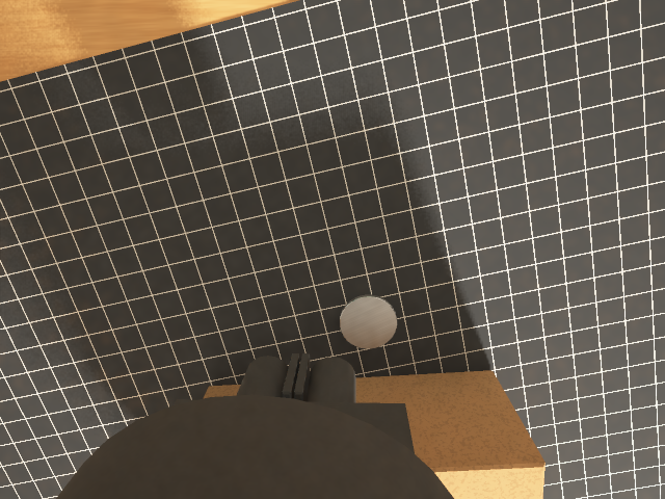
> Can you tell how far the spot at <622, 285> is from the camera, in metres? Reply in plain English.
About 0.163 m from the camera.
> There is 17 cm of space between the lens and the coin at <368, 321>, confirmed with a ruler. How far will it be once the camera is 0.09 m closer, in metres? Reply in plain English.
That would be 0.08 m.
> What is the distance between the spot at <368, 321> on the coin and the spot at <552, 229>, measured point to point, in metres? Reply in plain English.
It comes to 0.072 m.
